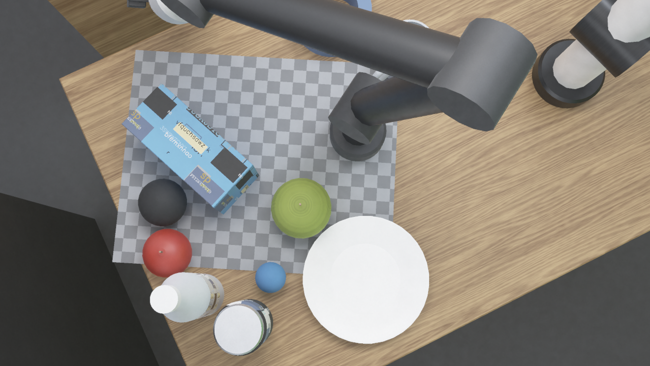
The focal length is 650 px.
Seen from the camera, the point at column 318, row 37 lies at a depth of 58.4 centimeters.
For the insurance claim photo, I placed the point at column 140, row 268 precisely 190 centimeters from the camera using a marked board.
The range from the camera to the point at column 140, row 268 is 190 centimeters.
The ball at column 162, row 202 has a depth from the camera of 89 centimeters.
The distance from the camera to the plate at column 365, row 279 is 93.7 centimeters.
